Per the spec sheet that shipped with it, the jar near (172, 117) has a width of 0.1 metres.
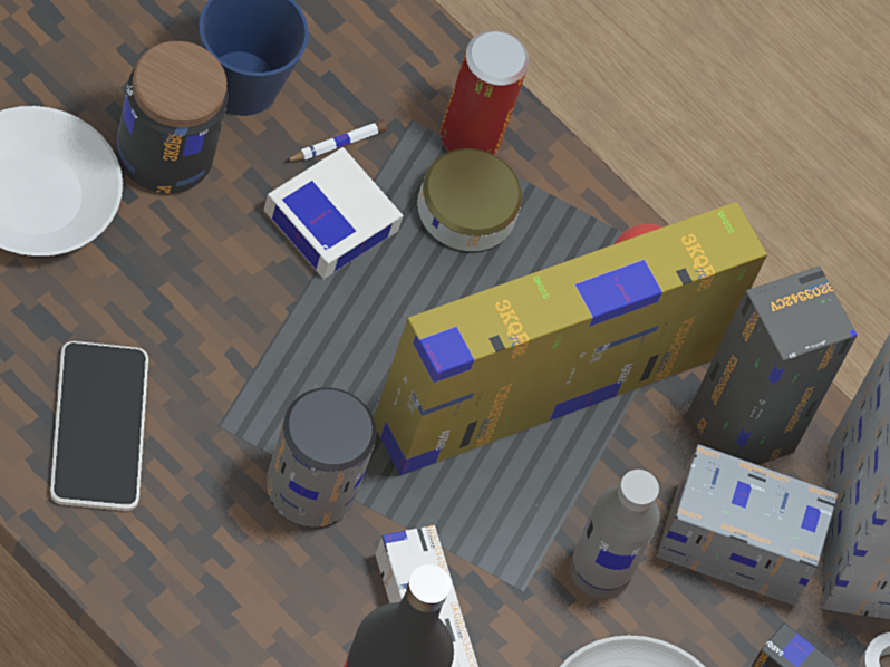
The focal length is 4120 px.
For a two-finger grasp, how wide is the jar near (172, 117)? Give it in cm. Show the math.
Real size = 10.0 cm (as stated)
No estimate is needed, so the answer is 10.0 cm.
